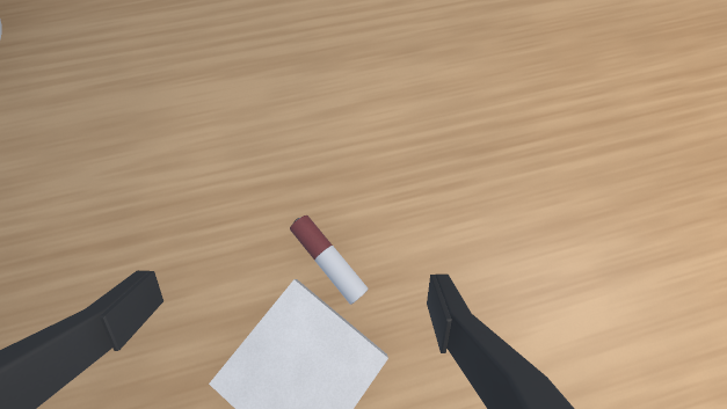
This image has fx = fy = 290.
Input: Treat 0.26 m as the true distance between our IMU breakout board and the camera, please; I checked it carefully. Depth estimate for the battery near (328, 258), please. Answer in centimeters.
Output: Around 12.8 centimeters.
